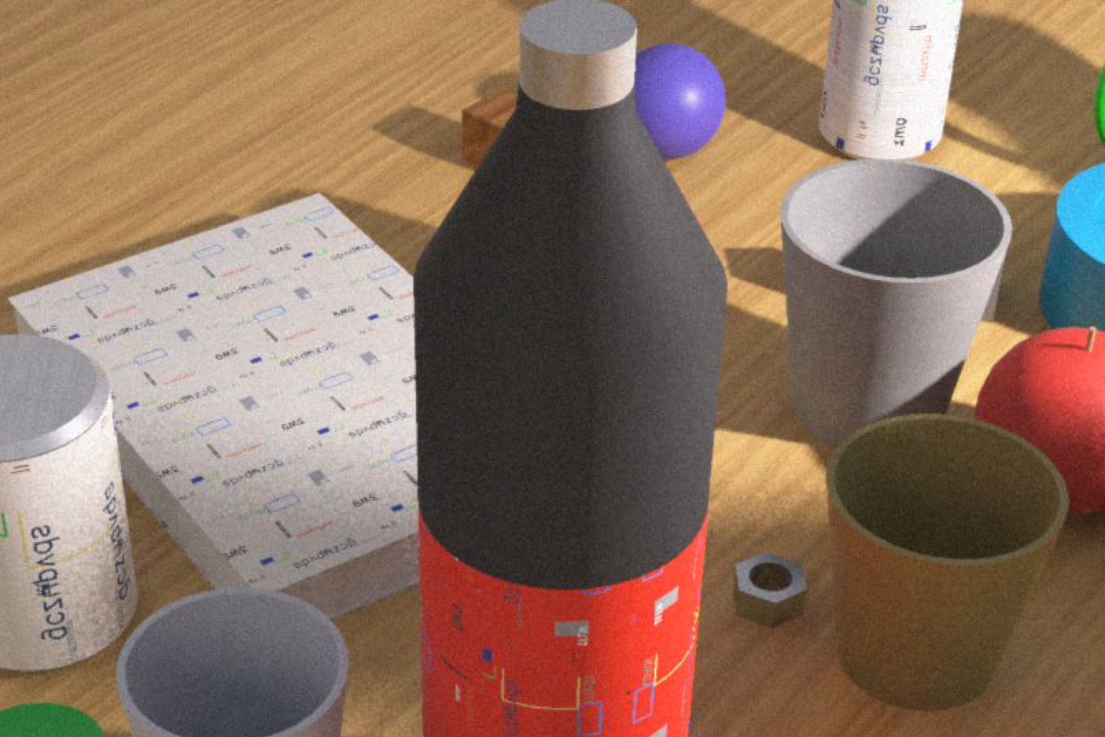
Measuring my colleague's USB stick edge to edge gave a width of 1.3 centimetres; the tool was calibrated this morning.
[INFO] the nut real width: 3 centimetres
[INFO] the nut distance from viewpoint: 86 centimetres
